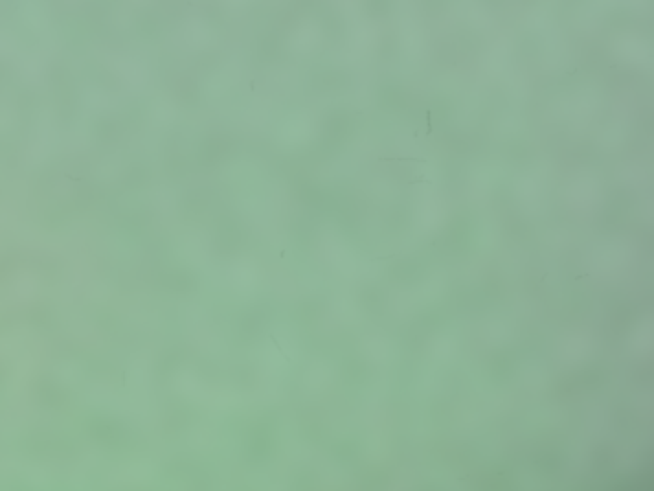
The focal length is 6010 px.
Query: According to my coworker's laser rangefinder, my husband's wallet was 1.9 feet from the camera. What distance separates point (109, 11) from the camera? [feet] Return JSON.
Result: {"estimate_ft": 4.9}
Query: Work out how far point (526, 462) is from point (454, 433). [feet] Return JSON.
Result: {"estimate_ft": 0.1}
